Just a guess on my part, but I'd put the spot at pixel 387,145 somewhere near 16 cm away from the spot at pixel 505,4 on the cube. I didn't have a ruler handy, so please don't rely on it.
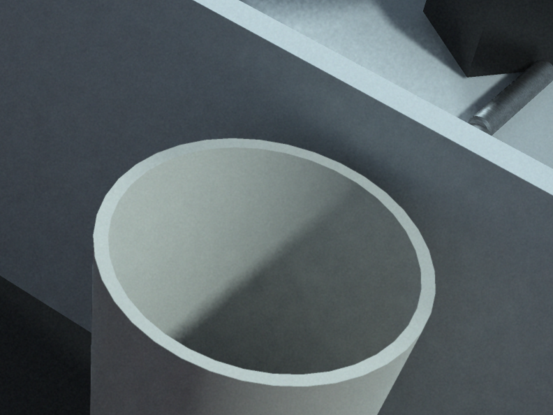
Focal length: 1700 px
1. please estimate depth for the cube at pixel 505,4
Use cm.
55.8 cm
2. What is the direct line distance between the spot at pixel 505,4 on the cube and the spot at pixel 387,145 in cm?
19.9 cm
